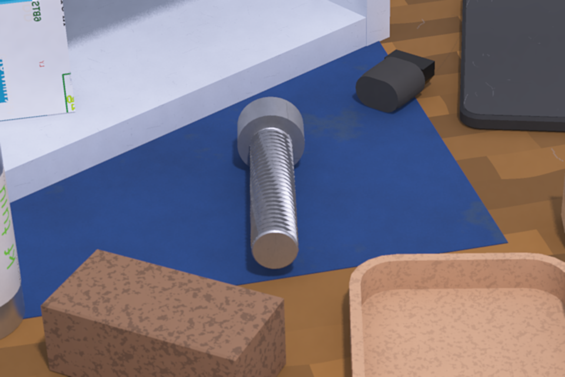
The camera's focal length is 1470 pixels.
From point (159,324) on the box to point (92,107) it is 19.8 cm.
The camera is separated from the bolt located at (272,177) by 63.6 cm.
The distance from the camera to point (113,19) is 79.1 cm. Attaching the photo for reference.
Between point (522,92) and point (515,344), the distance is 19.4 cm.
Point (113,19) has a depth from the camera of 79.1 cm.
